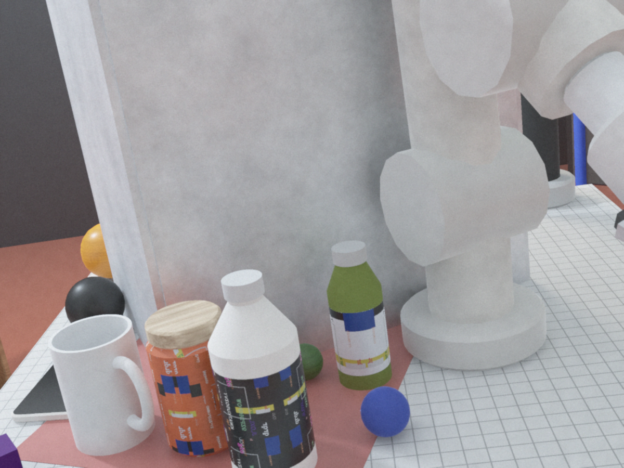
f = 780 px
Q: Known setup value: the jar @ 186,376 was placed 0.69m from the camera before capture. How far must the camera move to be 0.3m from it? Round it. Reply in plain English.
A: That would be 0.39m.
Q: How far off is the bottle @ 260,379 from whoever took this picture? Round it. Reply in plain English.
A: The camera is 0.63m from the bottle @ 260,379.
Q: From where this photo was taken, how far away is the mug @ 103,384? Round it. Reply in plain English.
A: The depth is 0.73m.
